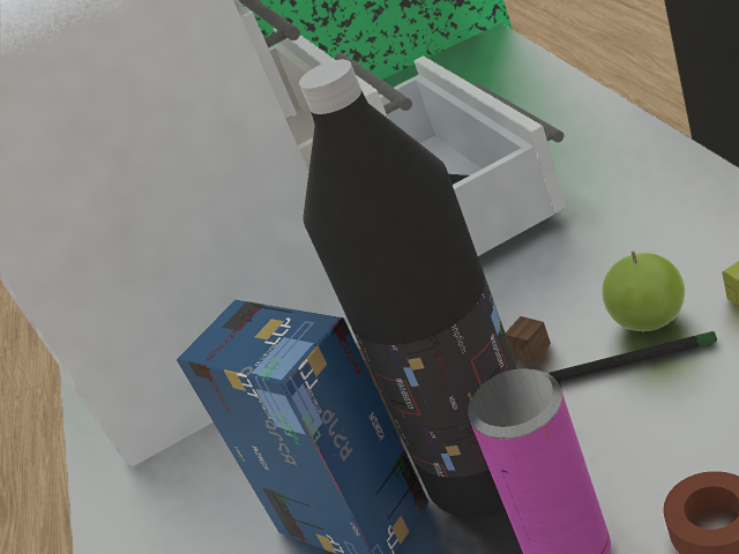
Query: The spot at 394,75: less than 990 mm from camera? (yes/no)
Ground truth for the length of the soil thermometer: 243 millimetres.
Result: No.
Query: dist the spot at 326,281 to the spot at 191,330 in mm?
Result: 117
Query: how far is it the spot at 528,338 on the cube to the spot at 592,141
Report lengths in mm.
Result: 318
